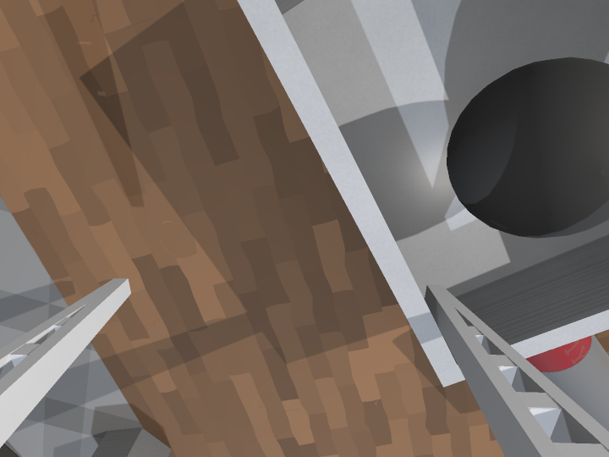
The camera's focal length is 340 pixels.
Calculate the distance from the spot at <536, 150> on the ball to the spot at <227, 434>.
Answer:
Roughly 17.1 cm in a straight line.
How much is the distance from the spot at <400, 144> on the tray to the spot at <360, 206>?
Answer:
3.4 cm
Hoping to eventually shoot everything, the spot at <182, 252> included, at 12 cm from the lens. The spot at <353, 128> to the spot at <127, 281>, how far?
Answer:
8.7 cm or so.
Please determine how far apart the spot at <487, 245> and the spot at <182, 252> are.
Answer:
The distance is about 11.1 cm.
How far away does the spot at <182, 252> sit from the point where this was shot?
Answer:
The depth is 12.7 cm.
